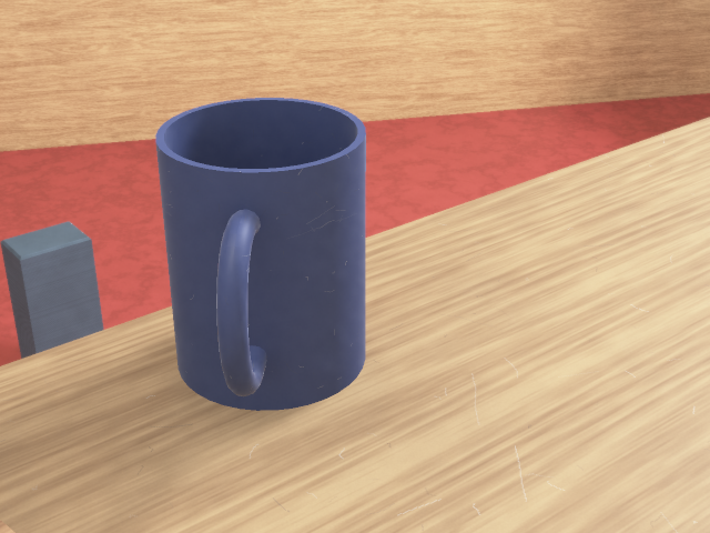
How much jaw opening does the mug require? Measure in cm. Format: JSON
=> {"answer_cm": 7.4}
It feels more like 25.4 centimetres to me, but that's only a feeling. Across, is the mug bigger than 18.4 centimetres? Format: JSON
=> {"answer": false}
